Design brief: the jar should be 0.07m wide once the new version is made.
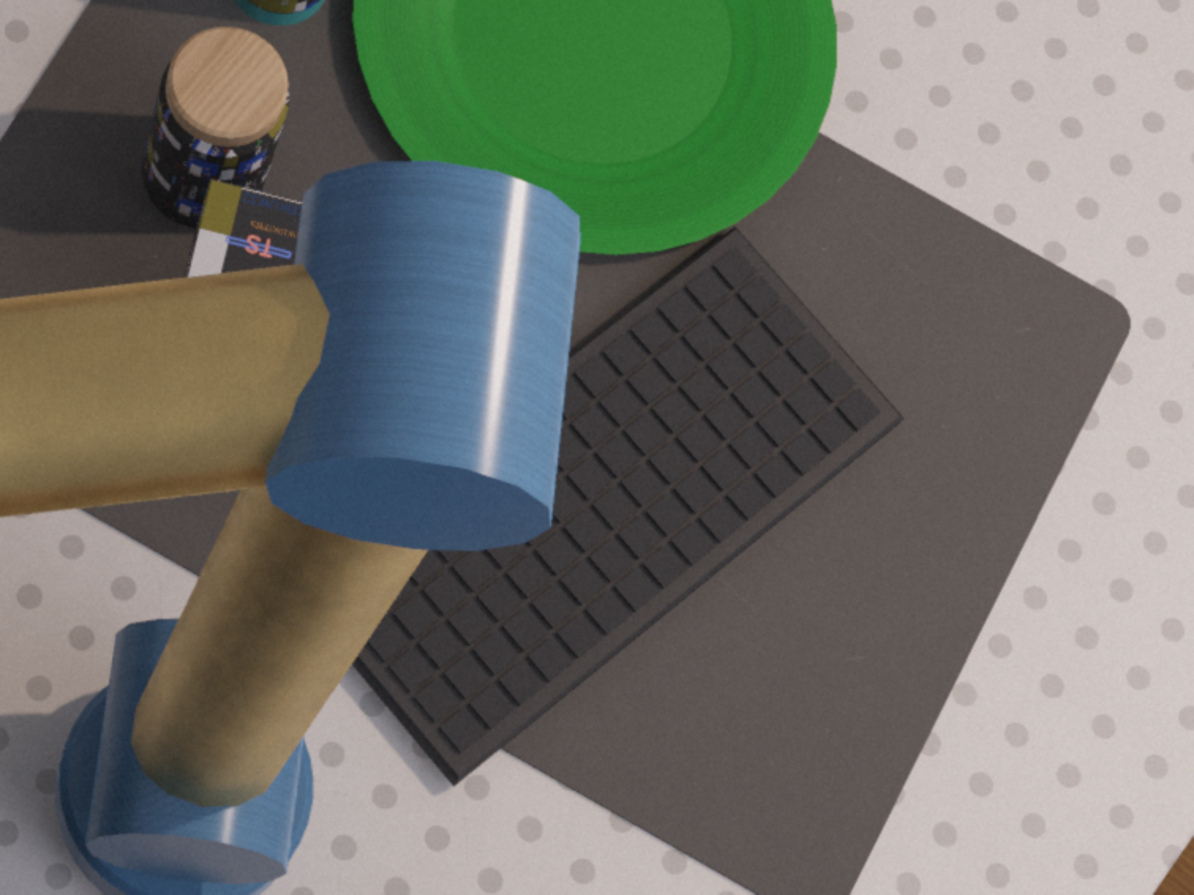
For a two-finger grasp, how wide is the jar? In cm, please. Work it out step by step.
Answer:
Distance from the camera ≈ 184.6 cm
Endpoints: (153, 112), (275, 143)
Size in pixels = √((275 - 153)² + (143 - 112)²) = 126 px
Focal length ≈ 3860 px
Physical size = distance from the camera · size in pixels / focal length = 184.6 · 126 / 3860 = 6.0 cm
